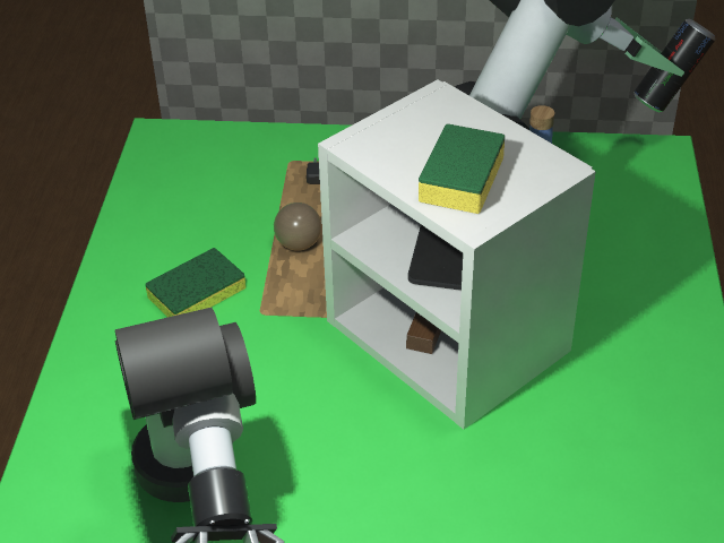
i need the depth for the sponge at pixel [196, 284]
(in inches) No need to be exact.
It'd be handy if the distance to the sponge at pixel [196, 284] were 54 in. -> 65
